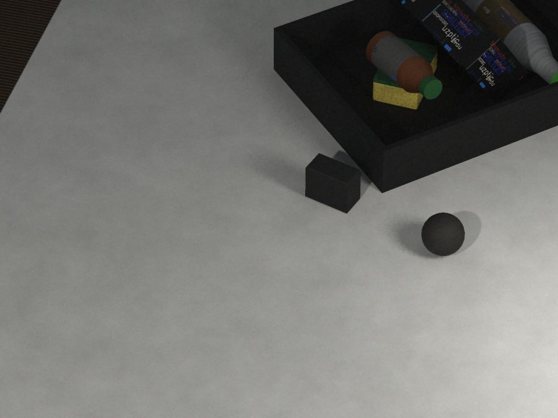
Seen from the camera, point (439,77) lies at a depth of 3.33 m.
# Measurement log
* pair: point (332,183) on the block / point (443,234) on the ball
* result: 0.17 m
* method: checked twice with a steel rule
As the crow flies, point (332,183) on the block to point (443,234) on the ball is 0.17 m.
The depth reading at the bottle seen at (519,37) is 3.24 m.
